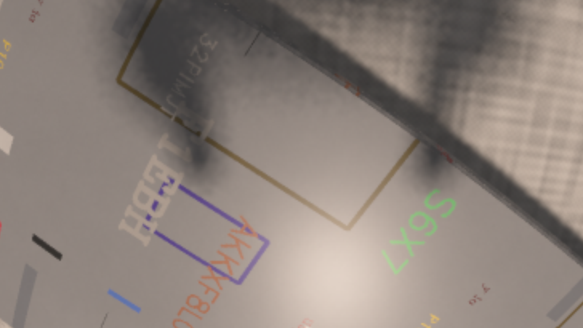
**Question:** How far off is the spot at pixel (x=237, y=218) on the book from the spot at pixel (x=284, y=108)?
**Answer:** 3.7 cm.

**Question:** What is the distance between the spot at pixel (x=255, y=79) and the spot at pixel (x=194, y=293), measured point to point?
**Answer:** 7.5 cm.

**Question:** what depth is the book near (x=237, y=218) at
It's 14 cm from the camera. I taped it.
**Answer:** 14 cm.

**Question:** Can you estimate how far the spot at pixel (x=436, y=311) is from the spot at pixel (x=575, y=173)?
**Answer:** 6.9 cm.

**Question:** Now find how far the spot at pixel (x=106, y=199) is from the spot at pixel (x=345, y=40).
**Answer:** 9.3 cm.

